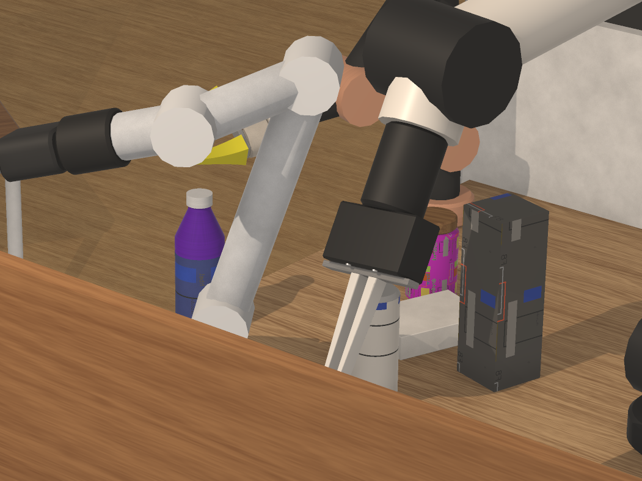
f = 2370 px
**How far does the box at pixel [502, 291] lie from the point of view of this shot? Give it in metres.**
Around 2.57 m.

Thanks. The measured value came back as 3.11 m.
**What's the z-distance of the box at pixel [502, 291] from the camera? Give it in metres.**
Depth: 3.11 m.

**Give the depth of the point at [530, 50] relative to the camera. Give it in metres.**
2.64 m from the camera.

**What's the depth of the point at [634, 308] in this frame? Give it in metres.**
That's 3.42 m.

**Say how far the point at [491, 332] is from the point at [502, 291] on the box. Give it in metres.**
Straight line: 0.06 m.

